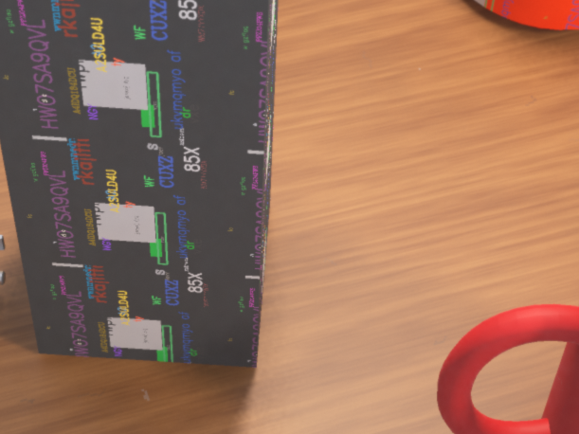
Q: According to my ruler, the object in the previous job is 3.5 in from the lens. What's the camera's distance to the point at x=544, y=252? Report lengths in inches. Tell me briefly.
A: That's 20.3 in.
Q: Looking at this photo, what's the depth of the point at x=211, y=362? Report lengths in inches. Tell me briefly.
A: 18.9 in.
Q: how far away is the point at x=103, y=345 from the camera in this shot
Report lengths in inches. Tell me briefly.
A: Its depth is about 18.7 in.
